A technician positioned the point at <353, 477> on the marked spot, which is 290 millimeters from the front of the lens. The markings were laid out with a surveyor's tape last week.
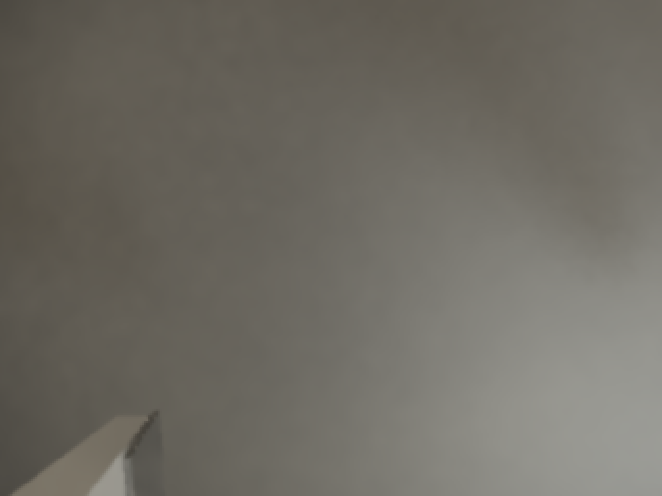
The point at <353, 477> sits 290 millimeters from the camera.
